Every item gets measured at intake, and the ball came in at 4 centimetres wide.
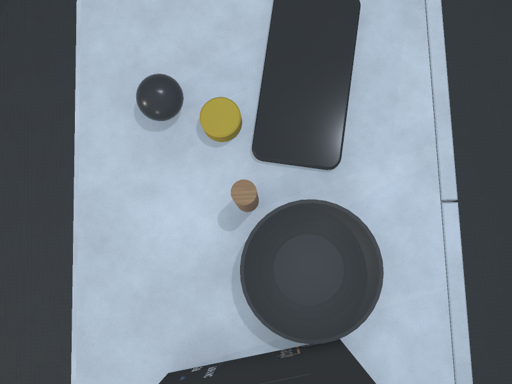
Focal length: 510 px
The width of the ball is 4 centimetres.
